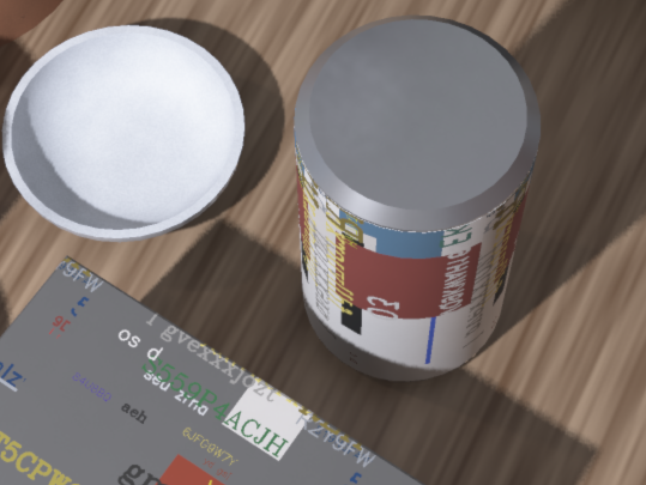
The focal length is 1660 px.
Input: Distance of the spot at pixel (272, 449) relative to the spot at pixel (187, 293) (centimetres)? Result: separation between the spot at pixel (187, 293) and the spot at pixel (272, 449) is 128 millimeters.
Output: Using the given value, 12.8 cm.
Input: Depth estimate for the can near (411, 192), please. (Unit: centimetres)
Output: 50.2 cm from the camera.
